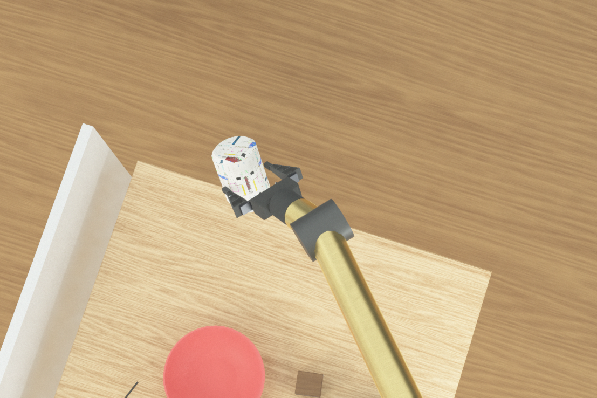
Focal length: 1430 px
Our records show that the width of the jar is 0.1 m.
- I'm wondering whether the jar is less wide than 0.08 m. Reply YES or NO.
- NO.
